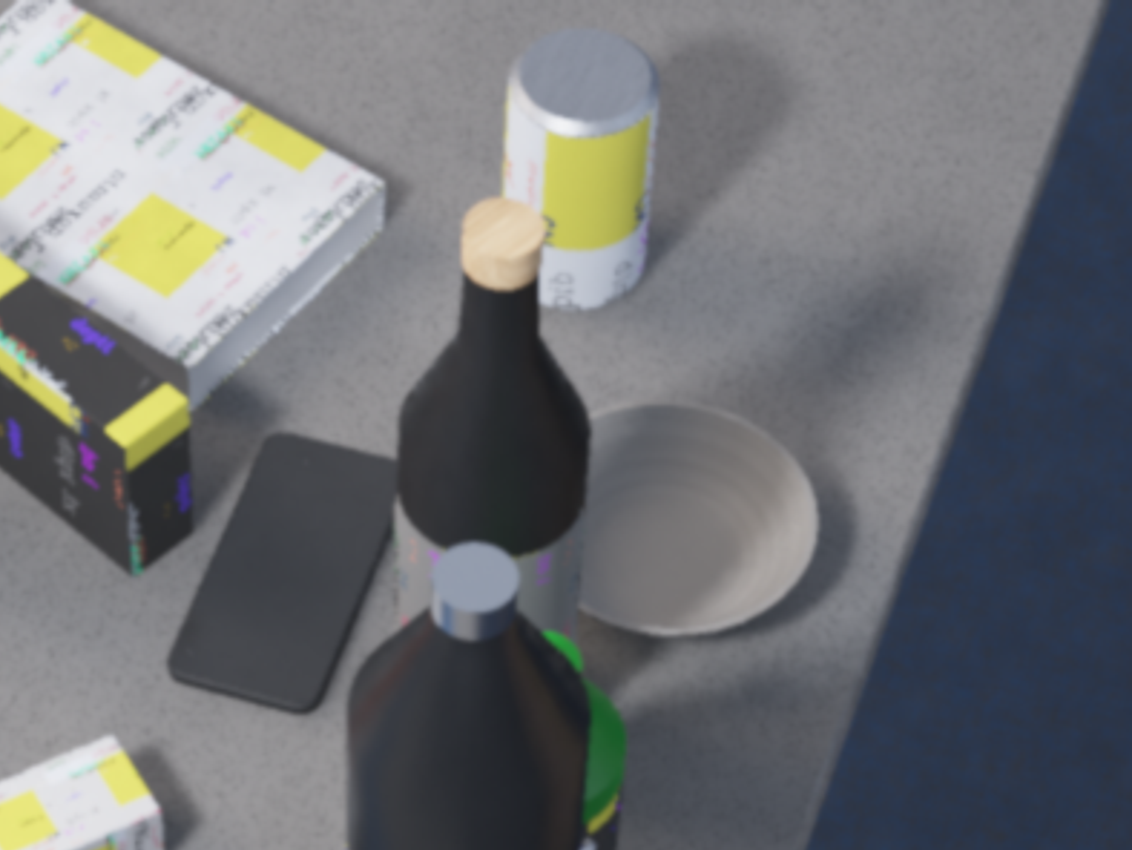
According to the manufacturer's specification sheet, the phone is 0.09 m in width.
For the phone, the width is 0.09 m.
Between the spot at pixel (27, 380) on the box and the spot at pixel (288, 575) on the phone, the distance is 0.19 m.
